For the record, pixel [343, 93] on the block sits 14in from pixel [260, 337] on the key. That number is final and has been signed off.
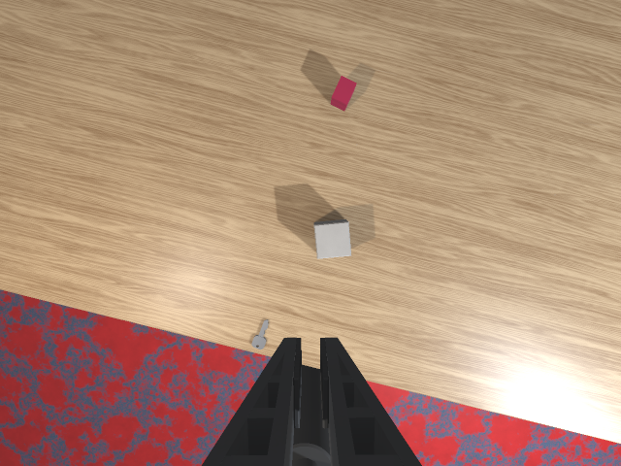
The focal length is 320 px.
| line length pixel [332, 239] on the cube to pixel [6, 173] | 19in. |
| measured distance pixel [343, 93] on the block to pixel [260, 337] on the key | 14in. |
